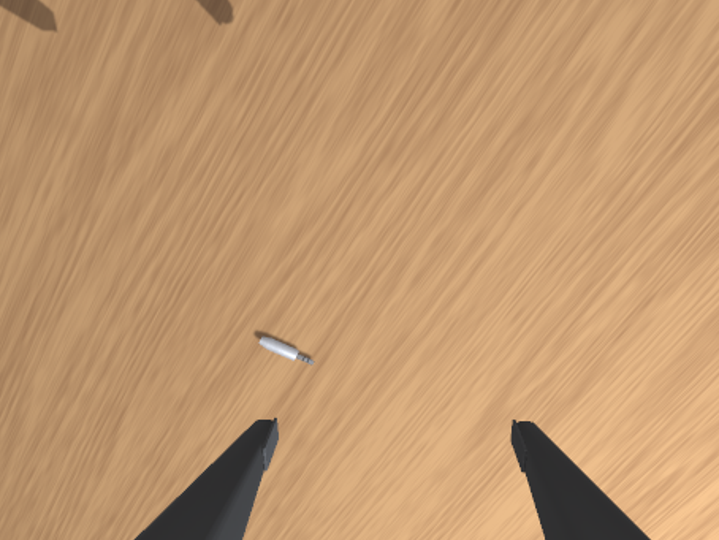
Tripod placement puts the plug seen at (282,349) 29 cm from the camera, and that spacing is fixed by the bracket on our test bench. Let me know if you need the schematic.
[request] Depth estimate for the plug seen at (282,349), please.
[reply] 29 cm
